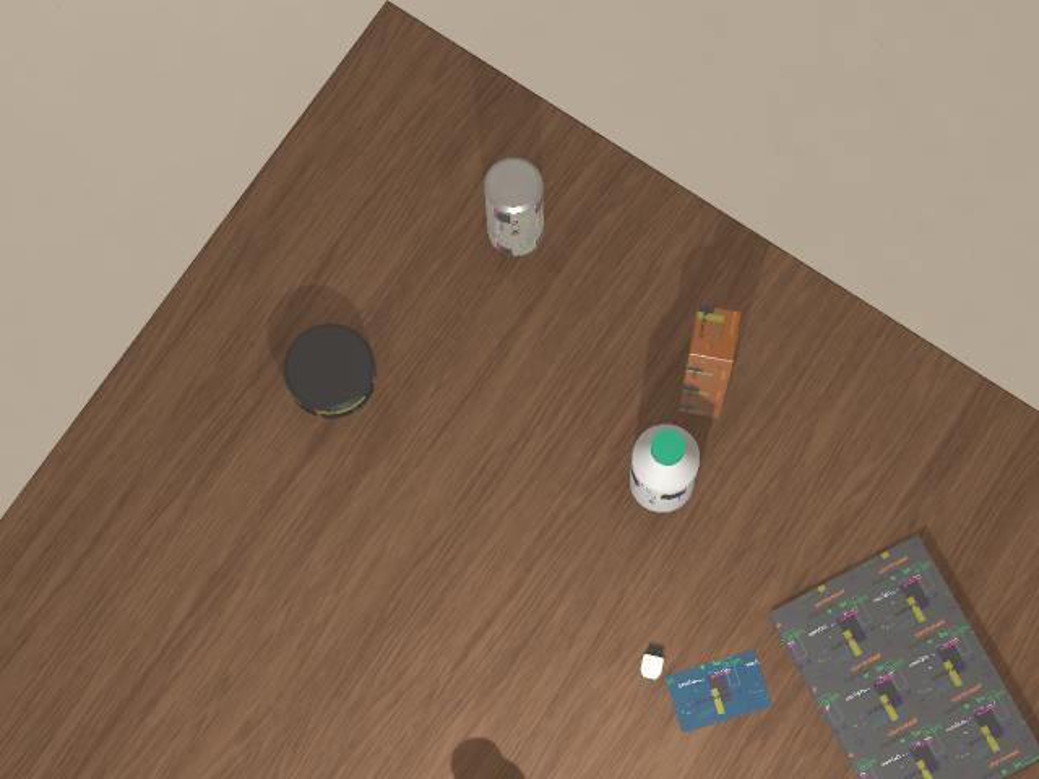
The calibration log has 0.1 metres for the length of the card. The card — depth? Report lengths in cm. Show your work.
Physical size = 10.0 cm (your figure)
Endpoints: (674, 704), (762, 677)
Size in the image = sqrt((762 - 674)**2 + (704 - 677)**2) = 92 px
Focal length ~ 2560 px
Depth = focal length * physical size / size in the image = 2560 * 10.0 / 92 = 278.3 cm
